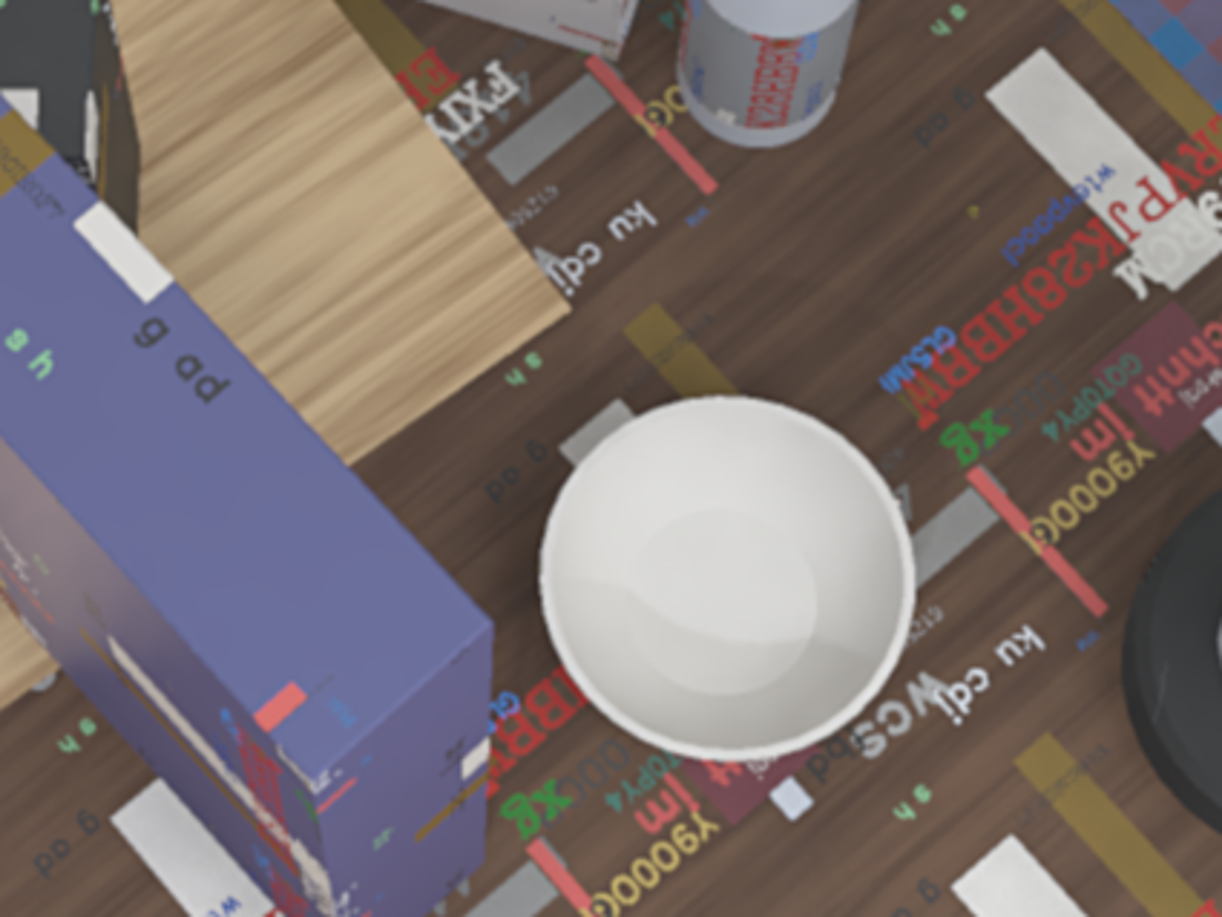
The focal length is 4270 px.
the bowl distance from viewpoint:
127 cm.
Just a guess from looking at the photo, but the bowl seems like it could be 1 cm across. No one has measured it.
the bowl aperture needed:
11 cm.
